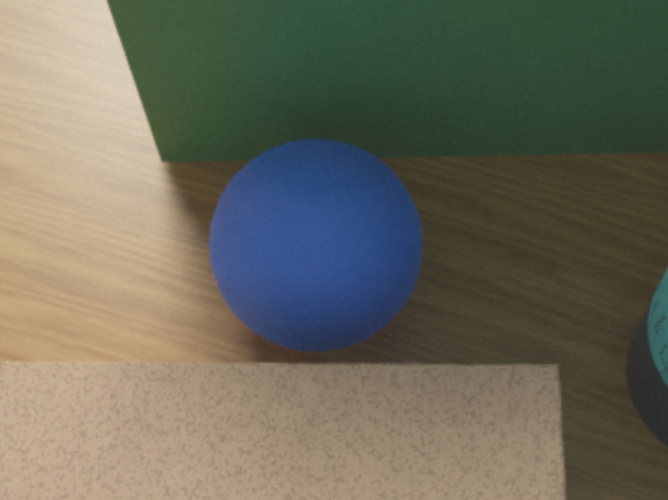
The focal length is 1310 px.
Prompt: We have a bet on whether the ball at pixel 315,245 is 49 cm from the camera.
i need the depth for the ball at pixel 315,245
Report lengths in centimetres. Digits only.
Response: 37.8

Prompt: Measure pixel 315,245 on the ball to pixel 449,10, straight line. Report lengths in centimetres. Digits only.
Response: 7.8

